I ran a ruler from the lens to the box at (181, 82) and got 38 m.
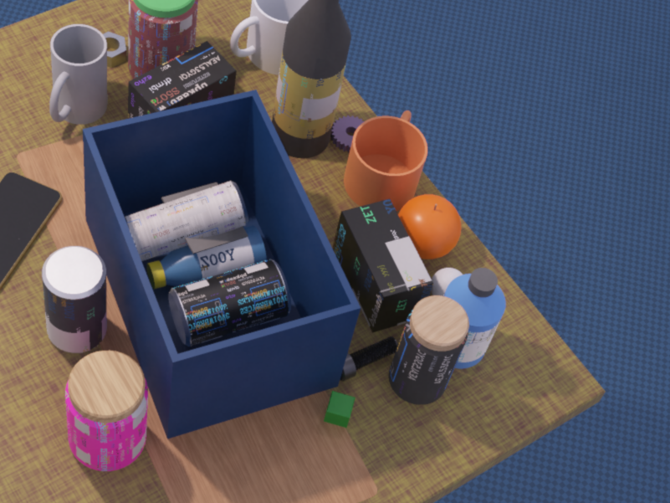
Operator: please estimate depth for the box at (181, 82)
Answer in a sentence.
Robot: It looks closer to 1.61 m, so I'd double-check that 38 m.
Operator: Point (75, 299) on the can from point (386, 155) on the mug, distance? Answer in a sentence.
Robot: That's roughly 0.48 m.
